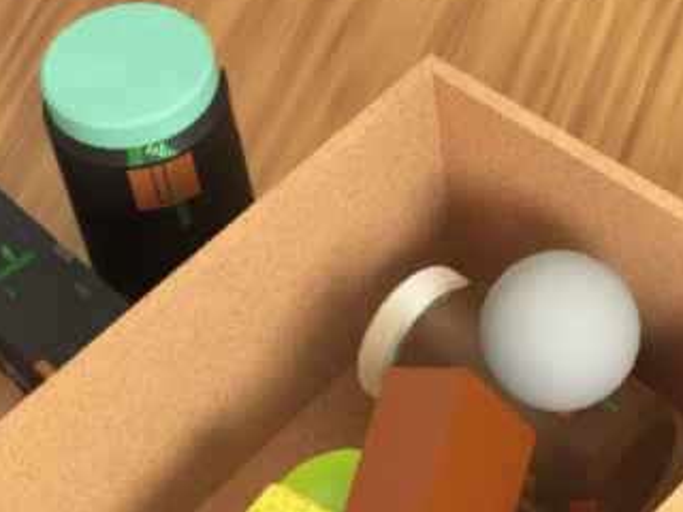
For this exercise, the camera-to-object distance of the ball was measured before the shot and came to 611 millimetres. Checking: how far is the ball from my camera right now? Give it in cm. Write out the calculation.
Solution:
Distance = 61.1 cm, as given
There's nothing to calculate: the depth is 61.1 cm.
